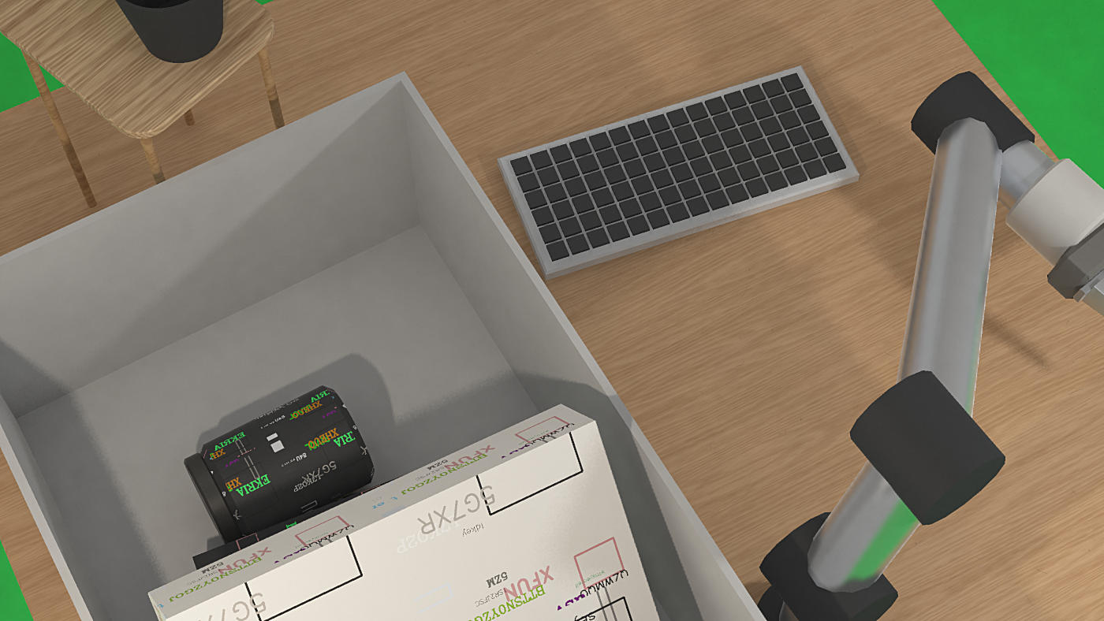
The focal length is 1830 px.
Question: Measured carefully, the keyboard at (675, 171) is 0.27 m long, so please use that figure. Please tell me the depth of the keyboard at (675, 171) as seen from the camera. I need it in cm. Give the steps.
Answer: True span: about 27.0 cm (your figure)
Endpoints: (521, 219), (830, 120)
Span in the image = sqrt((830 - 521)^2 + (219 - 120)^2) = 324 px
Depth = focal length * true span / span in the image = 1830 * 27.0 / 324 = 152.5 cm
